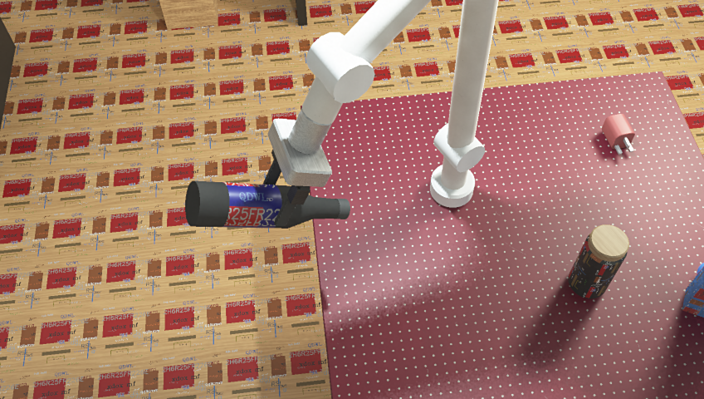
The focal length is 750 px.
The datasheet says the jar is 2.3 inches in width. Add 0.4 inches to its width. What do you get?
2.7 inches.

